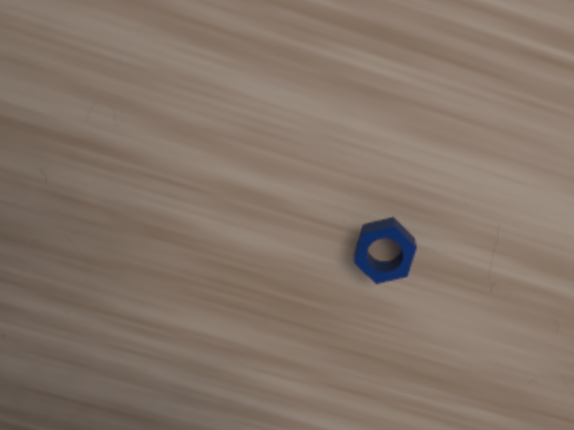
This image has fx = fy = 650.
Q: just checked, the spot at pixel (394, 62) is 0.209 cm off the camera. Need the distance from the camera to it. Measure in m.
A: That 0.209 cm doesn't fit this picture. I'd estimate 0.209 meters.
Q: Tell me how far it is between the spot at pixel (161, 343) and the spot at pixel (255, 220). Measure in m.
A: 0.062 meters
